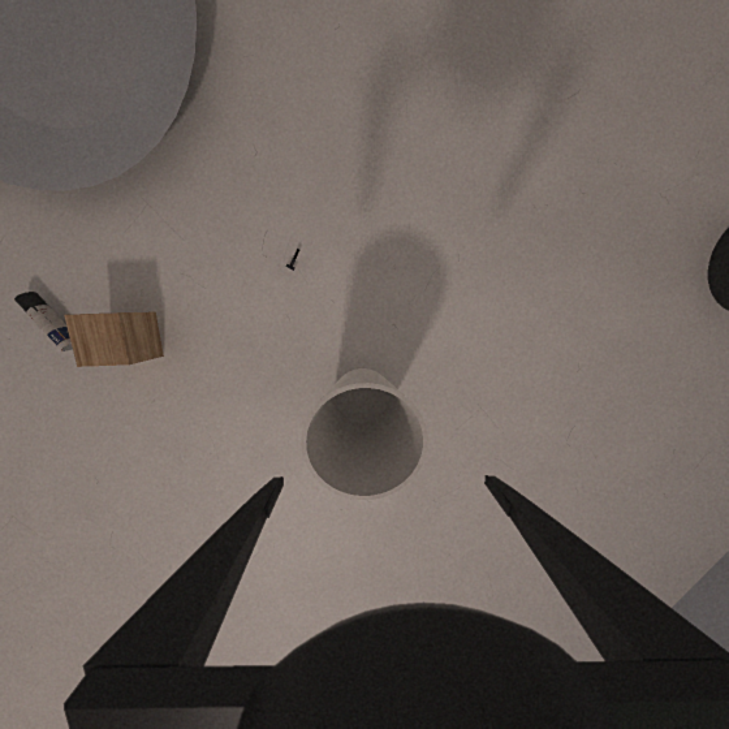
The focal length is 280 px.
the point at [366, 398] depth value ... 254 millimeters
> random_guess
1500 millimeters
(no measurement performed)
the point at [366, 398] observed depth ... 254 millimeters
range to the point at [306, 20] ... 200 millimeters
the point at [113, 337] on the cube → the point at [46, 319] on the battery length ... 79 millimeters
